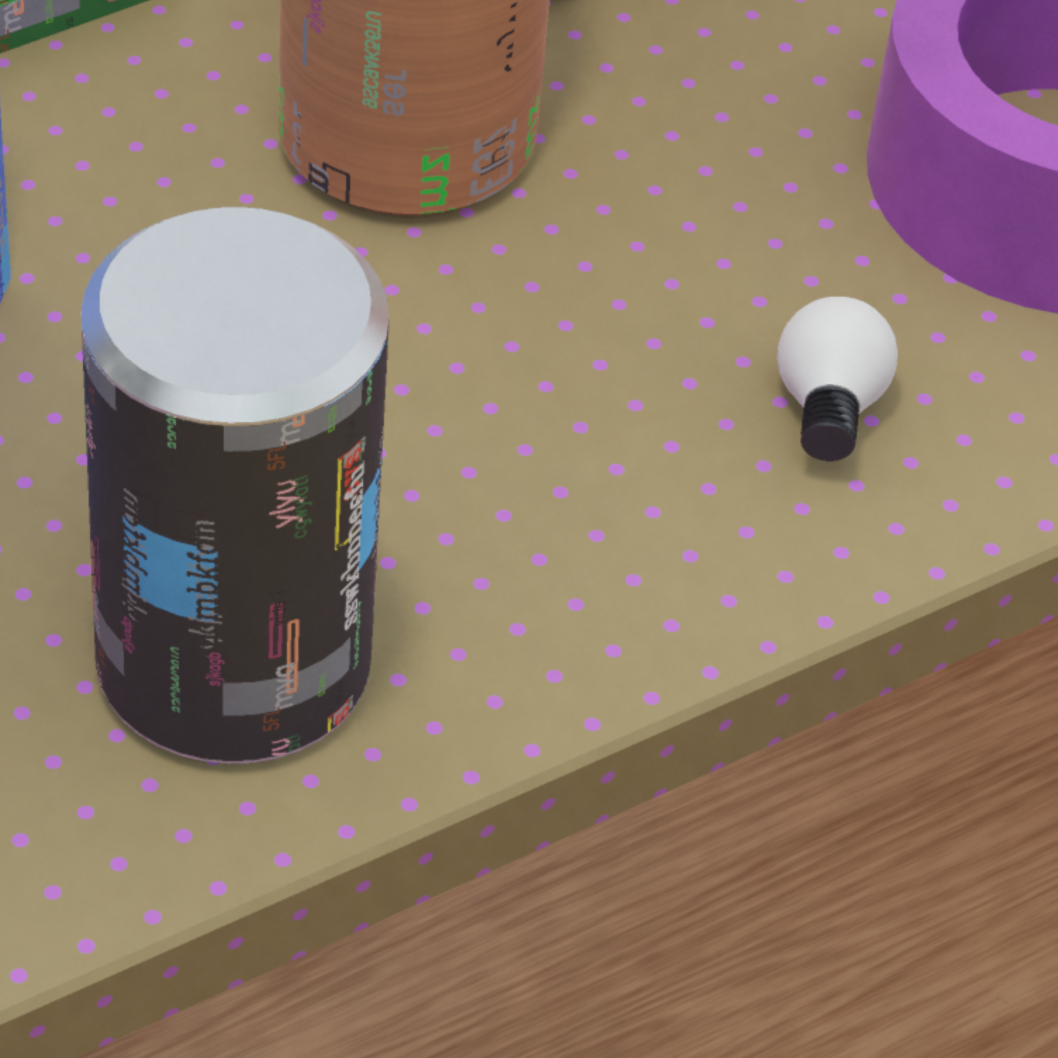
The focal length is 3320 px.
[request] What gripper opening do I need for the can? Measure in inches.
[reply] 2.5
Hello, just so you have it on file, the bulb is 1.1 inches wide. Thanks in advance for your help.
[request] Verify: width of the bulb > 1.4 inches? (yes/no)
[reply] No
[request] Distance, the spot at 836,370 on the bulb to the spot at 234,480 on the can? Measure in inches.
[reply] 8
